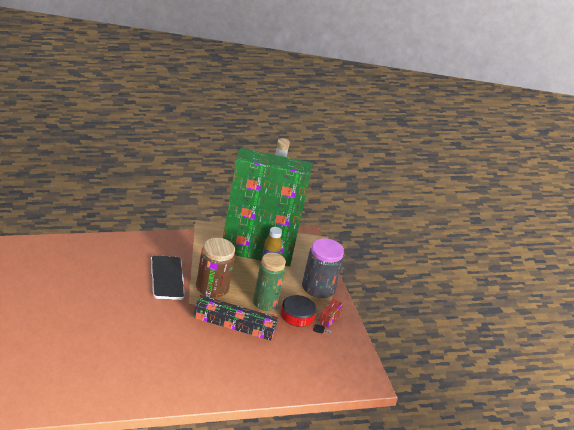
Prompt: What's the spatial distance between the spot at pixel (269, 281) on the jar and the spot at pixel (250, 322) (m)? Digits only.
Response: 0.11

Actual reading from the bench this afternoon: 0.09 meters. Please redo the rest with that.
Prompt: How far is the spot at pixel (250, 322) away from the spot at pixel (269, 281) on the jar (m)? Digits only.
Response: 0.09

